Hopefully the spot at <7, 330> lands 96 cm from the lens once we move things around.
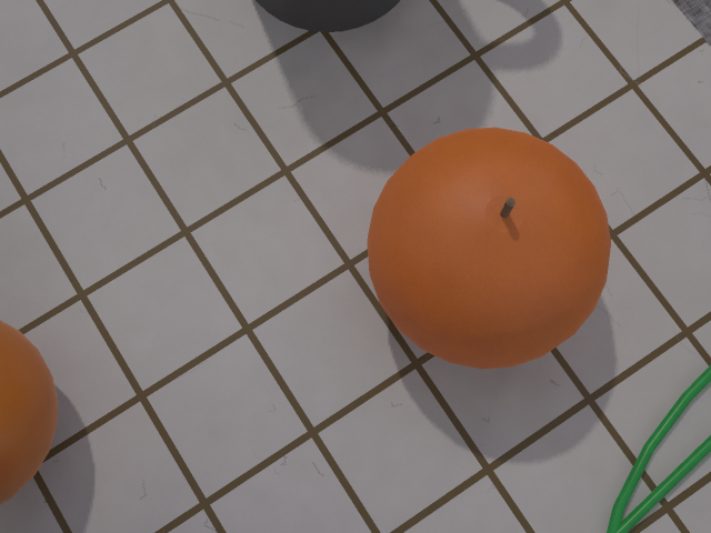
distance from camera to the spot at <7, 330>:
26 cm
